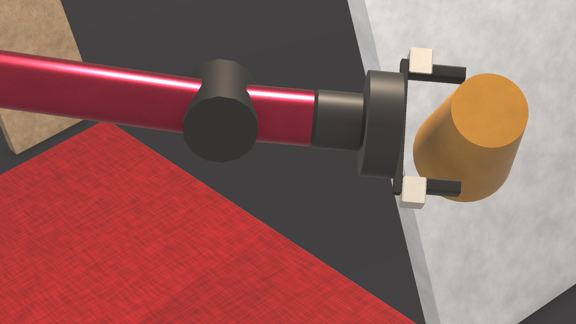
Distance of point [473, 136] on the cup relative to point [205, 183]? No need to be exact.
about 101 in
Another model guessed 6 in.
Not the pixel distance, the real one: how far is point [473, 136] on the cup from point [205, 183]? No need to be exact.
about 101 in
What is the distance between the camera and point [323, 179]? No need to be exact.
about 133 in
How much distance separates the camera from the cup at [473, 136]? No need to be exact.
about 38 in
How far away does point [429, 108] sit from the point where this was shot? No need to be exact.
about 95 in
